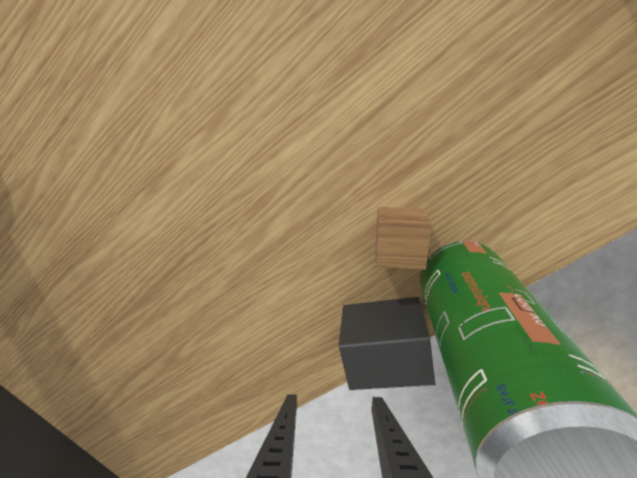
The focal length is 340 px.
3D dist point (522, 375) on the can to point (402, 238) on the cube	9.5 cm
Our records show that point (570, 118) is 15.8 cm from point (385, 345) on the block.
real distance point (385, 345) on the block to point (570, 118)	15.8 cm
